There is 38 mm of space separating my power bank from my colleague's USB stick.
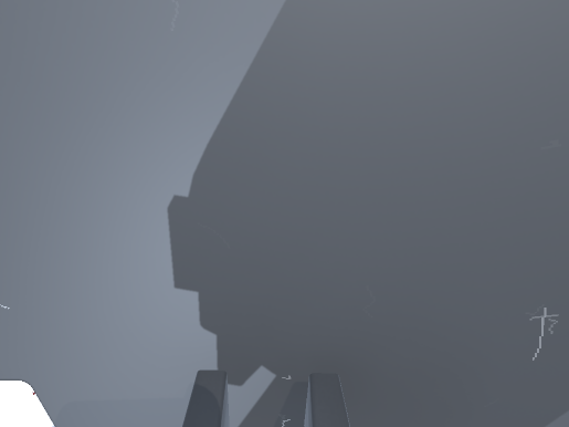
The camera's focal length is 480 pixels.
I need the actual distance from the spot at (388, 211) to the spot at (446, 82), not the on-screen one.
~27 mm

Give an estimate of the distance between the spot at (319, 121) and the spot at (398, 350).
They're about 61 mm apart.

